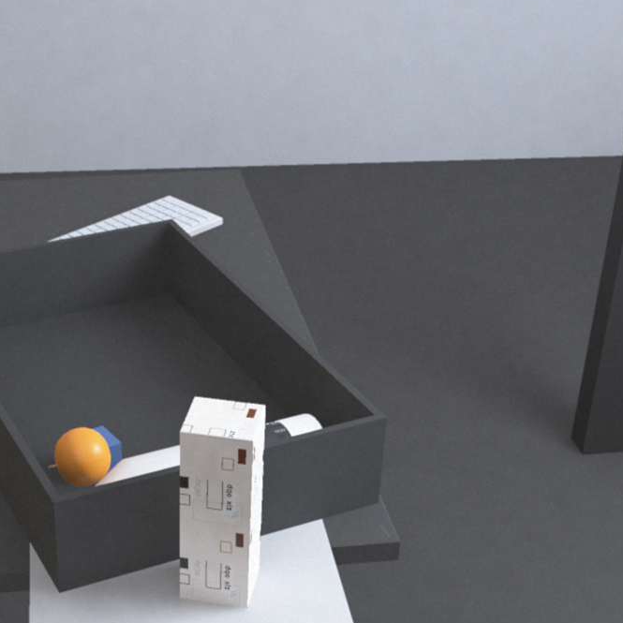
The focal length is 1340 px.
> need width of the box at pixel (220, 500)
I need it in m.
Something like 0.08 metres.
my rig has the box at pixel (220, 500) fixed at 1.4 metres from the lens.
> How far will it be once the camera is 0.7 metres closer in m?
That comes to 0.7 metres.
